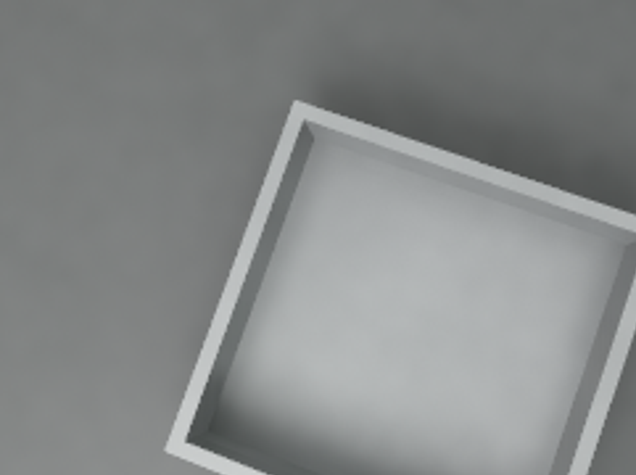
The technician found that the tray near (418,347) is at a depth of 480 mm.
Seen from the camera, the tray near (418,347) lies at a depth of 480 mm.
